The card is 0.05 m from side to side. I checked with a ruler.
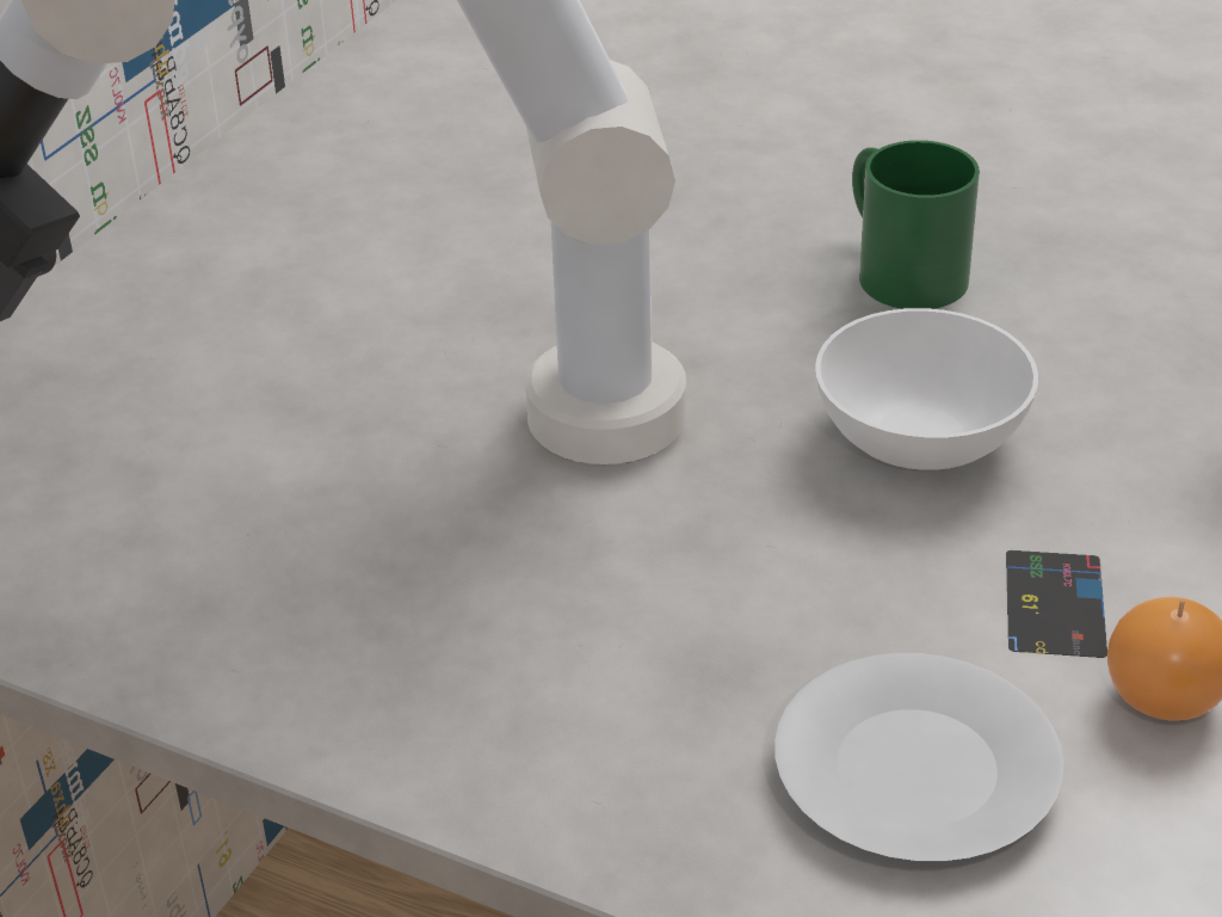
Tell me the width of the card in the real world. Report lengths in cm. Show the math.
True size = 5.0 cm (your figure)
There's nothing to calculate: the width is 5.0 cm.
